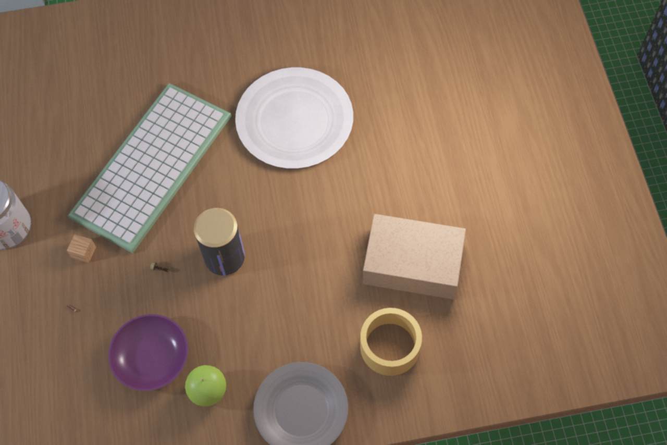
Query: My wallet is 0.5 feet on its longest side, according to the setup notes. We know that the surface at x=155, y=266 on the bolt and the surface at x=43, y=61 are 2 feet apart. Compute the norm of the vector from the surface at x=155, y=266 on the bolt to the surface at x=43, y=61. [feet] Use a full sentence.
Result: The Euclidean distance from the surface at x=155, y=266 on the bolt to the surface at x=43, y=61 measures 2 feet.
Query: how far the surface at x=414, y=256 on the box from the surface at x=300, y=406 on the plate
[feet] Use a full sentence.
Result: The vector from the surface at x=414, y=256 on the box to the surface at x=300, y=406 on the plate has a length of 1.2 feet.
